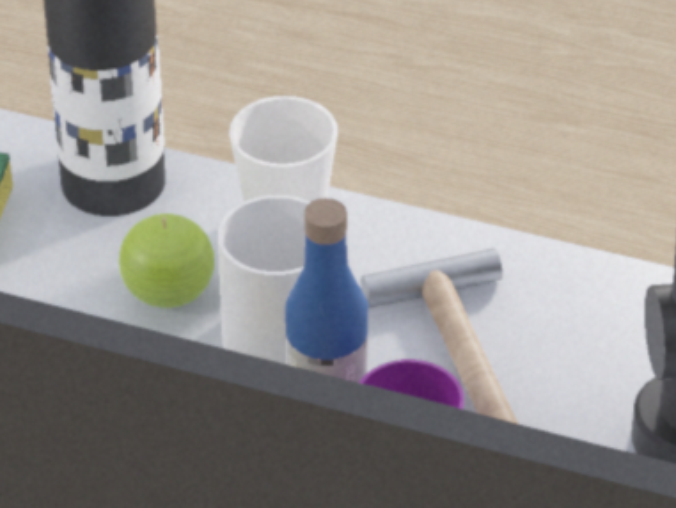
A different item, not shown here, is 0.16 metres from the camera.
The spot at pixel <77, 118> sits 2.17 metres from the camera.
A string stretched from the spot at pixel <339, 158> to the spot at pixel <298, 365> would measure 1.7 metres.
